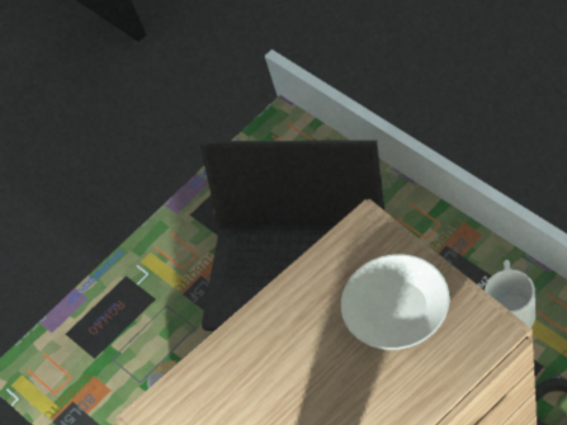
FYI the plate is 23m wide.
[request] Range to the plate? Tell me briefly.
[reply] Around 1.68m.
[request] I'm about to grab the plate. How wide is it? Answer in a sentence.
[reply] That 23m doesn't fit this picture. I'd estimate 0.15m.
